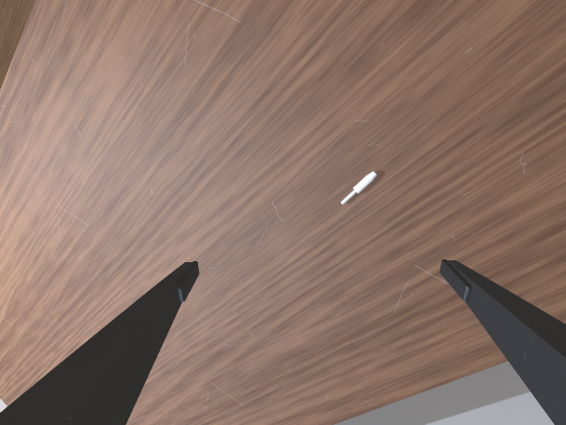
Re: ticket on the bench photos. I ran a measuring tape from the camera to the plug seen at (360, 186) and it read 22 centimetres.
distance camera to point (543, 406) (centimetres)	6
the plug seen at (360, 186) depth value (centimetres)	22
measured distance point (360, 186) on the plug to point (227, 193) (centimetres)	11
